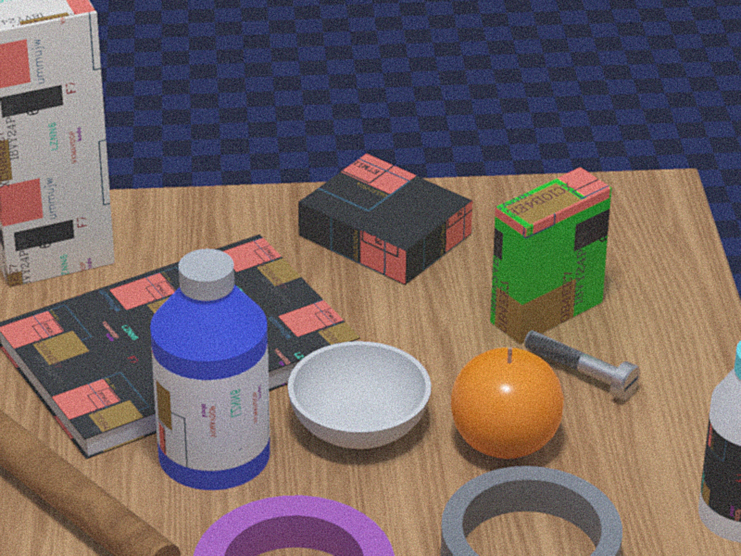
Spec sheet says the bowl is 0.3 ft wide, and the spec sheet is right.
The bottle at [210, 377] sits 4.8 ft from the camera.
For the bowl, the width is 0.3 ft.
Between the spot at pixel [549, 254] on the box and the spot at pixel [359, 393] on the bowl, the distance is 0.5 ft.
